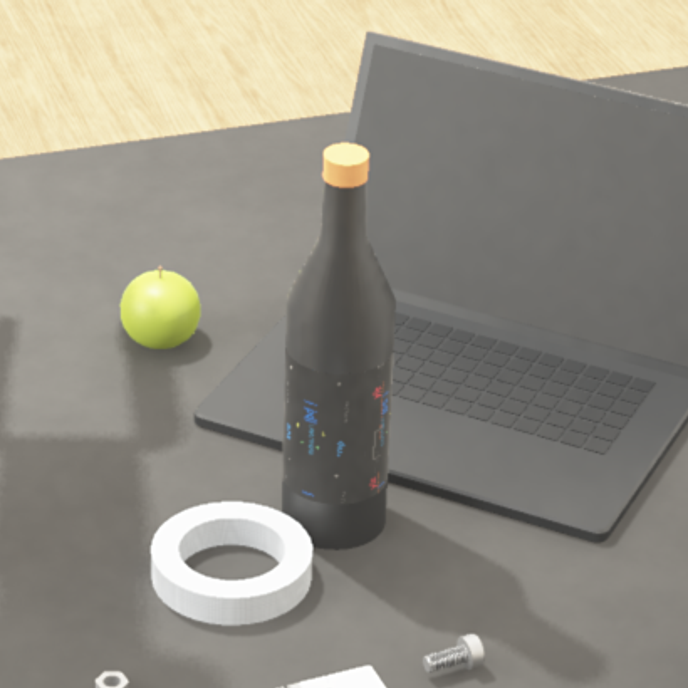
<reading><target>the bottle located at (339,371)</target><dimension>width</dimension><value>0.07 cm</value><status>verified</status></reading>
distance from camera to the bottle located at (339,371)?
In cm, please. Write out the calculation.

0.07 cm can't be right, so I'll go by the picture.
Actual size ≈ 7.4 cm
Endpoints: (285, 345), (392, 348)
Size in the image = sqrt((392 - 285)^2 + (348 - 345)^2) = 107 px
Focal length ≈ 2900 px
Depth = focal length * actual size / size in the image = 2900 * 7.4 / 107 = 200.6 cm
